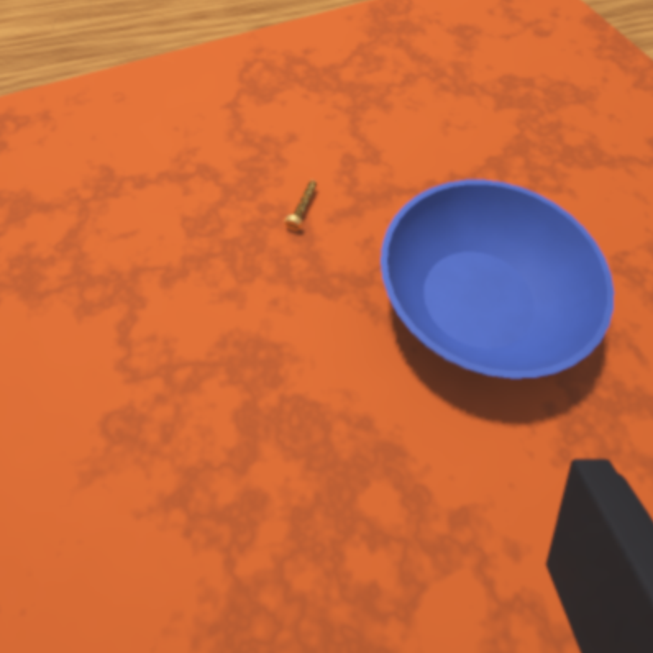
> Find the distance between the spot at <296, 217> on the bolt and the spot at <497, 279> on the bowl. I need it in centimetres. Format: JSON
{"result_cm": 11}
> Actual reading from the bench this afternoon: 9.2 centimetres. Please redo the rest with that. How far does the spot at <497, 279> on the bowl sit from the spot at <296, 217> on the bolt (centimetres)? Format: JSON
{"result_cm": 9.2}
